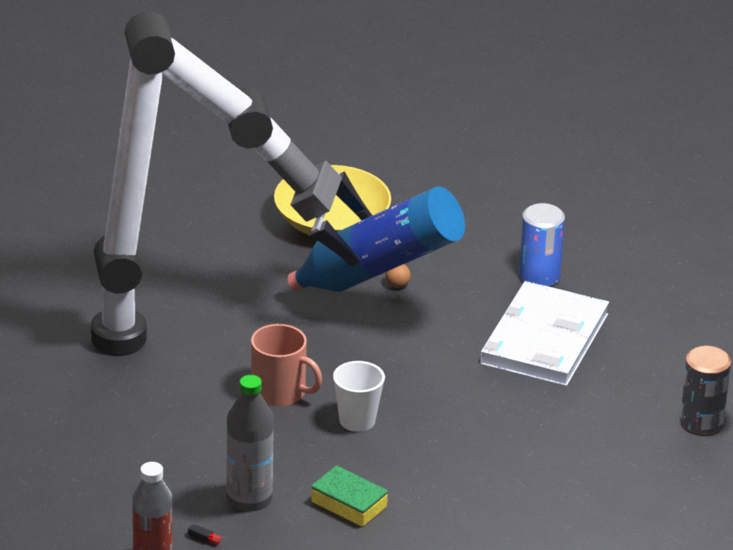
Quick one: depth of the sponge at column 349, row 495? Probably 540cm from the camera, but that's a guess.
That's 476cm.
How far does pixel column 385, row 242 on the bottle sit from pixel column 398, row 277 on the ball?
~20cm
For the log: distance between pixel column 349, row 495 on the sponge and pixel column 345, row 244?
45cm or so.
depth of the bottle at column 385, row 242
That's 503cm.
